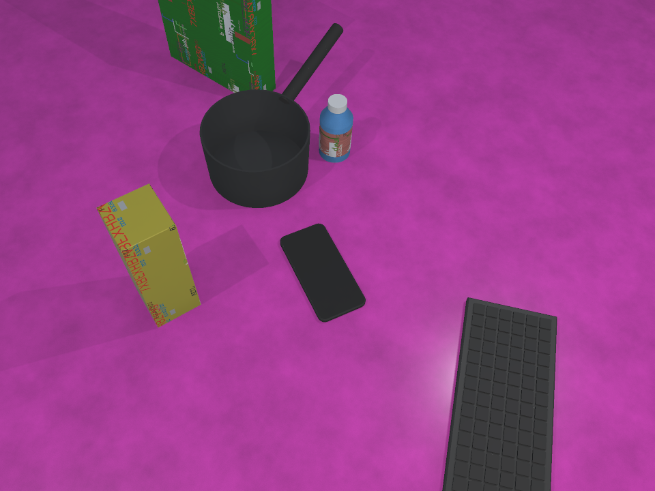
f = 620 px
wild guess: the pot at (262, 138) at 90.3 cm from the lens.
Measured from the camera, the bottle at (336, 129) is 97.3 cm away.
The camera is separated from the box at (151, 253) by 73.1 cm.
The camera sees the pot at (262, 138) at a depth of 105.9 cm.
